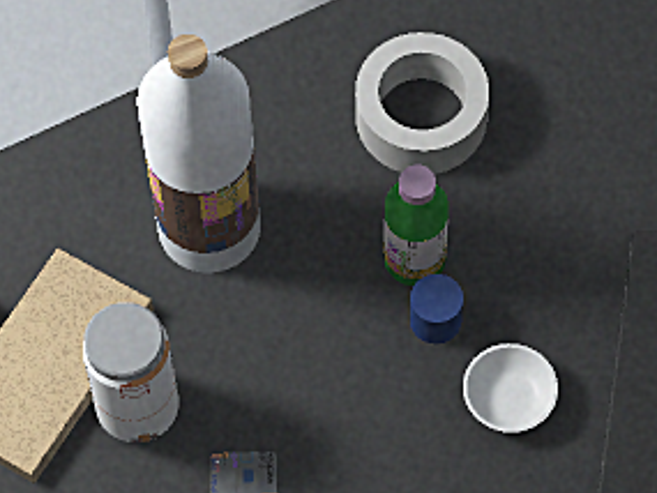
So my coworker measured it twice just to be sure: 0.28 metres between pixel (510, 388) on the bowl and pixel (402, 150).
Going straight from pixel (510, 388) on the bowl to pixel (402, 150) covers 0.28 metres.
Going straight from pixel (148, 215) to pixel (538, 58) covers 0.46 metres.
